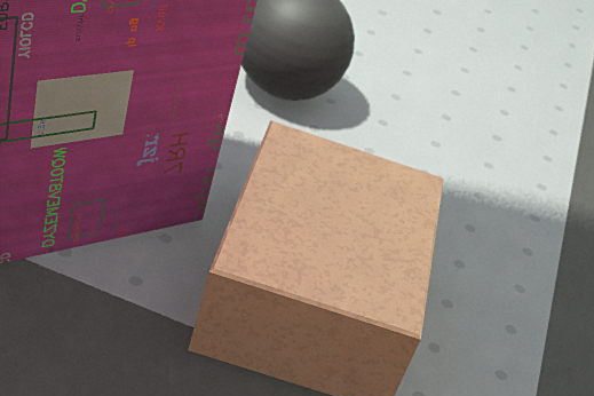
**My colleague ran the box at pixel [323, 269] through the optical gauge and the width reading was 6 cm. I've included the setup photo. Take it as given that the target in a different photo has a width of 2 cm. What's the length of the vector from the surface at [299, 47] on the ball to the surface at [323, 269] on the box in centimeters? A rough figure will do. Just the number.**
12

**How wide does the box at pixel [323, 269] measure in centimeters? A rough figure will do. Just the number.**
6

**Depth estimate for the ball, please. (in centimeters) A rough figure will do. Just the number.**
38

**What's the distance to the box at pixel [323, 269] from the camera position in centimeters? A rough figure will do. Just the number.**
29

